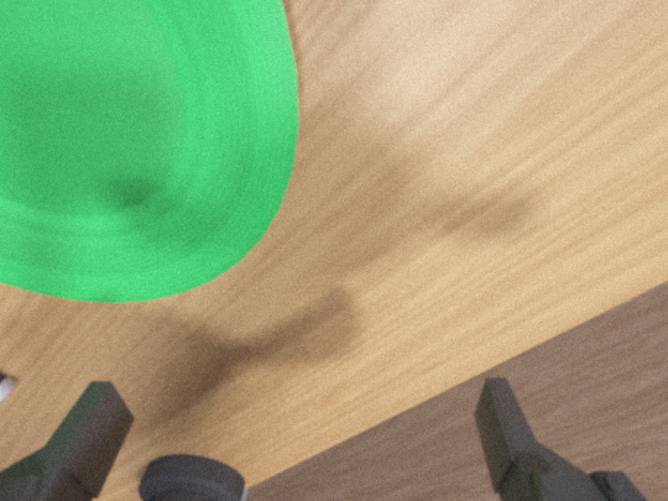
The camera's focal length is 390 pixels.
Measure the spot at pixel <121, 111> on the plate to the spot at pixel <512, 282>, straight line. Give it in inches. 7.9
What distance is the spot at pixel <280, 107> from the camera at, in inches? 5.7
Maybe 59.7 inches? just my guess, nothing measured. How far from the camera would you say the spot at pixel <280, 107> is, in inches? 5.7
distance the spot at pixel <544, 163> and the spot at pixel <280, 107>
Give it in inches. 4.5
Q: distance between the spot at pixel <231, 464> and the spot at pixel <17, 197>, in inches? 10.9
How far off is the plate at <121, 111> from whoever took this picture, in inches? 6.4
